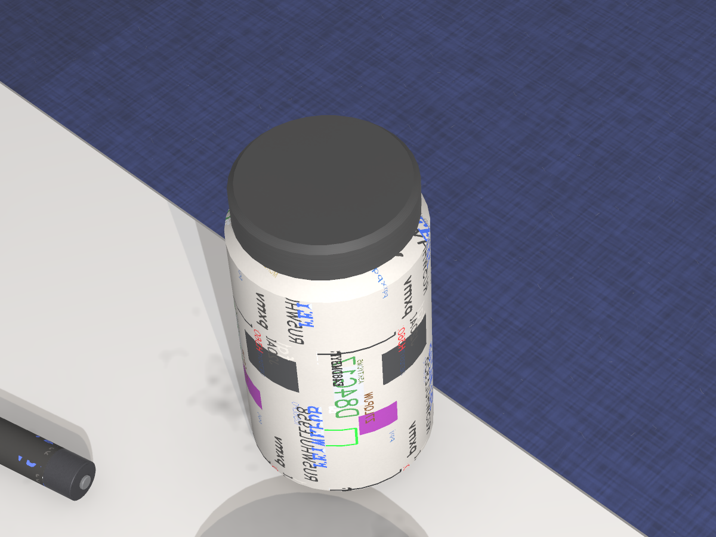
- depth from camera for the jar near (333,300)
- roughly 53 cm
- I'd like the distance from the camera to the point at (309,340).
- roughly 54 cm
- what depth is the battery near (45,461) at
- roughly 60 cm
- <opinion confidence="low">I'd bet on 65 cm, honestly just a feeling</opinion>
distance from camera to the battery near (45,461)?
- roughly 60 cm
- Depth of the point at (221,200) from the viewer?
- roughly 192 cm
